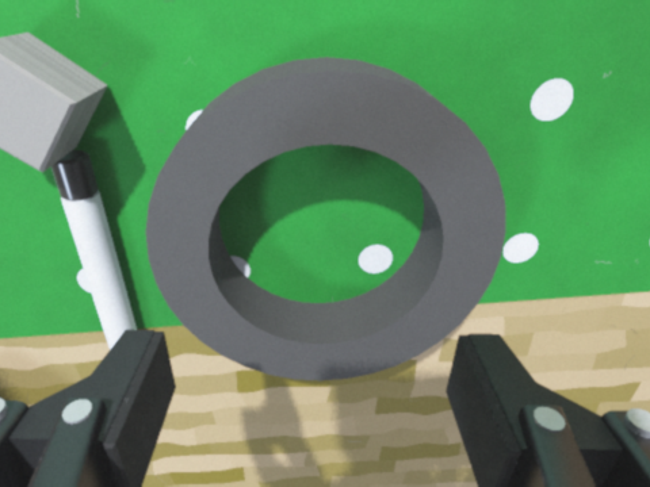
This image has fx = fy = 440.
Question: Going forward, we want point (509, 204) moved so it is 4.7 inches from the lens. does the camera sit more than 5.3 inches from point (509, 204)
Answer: yes

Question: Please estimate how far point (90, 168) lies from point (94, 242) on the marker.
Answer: ~1 inch

